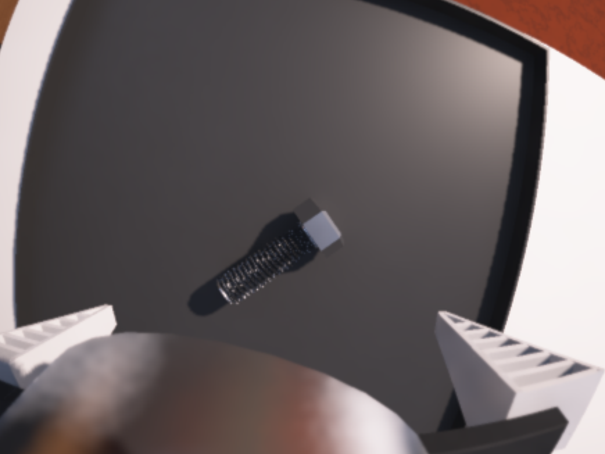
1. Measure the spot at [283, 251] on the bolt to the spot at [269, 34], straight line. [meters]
0.115 m
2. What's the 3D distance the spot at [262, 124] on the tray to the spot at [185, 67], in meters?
0.054 m
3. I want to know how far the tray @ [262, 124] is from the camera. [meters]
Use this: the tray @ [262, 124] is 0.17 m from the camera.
0.17 m
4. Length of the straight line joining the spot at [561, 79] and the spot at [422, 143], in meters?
0.129 m
